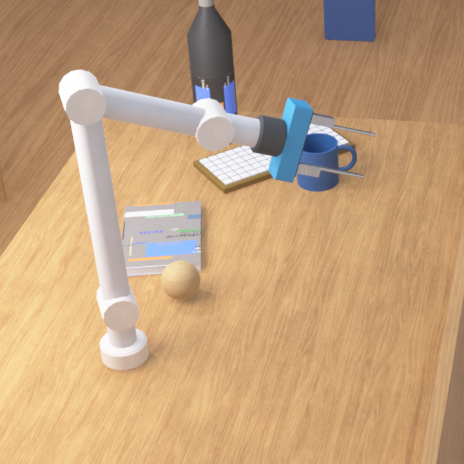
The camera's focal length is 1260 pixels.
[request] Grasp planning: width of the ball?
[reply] About 0.2 ft.
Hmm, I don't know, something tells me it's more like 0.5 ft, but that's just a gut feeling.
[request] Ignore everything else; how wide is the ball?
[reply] About 0.2 ft.
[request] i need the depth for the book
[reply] About 7.5 ft.
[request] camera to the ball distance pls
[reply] About 6.9 ft.
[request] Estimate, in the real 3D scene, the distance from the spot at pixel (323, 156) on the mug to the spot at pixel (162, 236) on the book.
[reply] About 1.1 ft.
